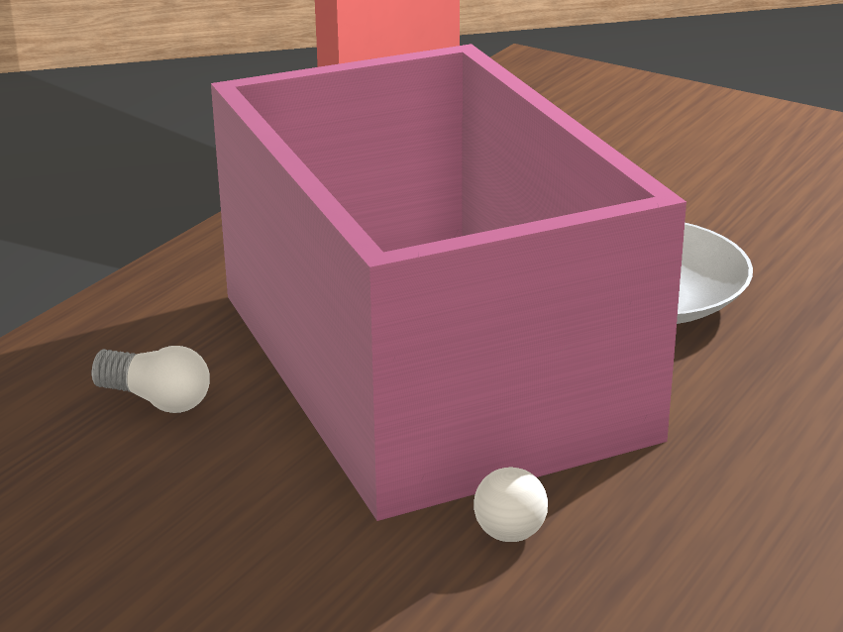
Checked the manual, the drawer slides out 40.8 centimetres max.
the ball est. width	4.2 centimetres
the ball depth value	86 centimetres
